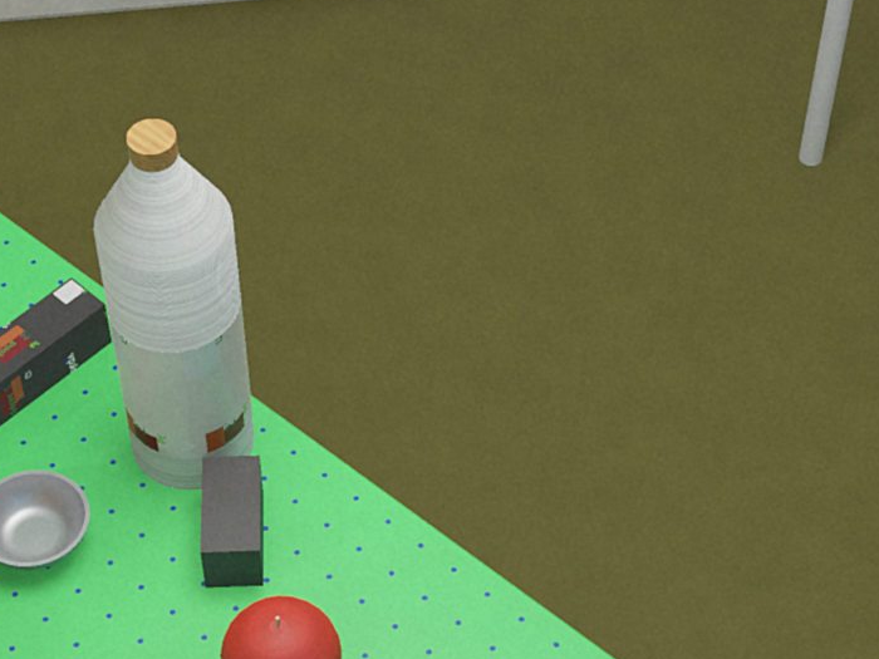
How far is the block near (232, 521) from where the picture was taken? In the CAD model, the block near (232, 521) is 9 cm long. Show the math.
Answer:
True size = 9.0 cm, as given
Edges: (231, 456), (231, 586)
Size in the image = 586 - 456 = 130 px
Focal length: about 2270 px
Depth = focal length * true size / size in the image = 2270 * 9.0 / 130 = 157.2 cm
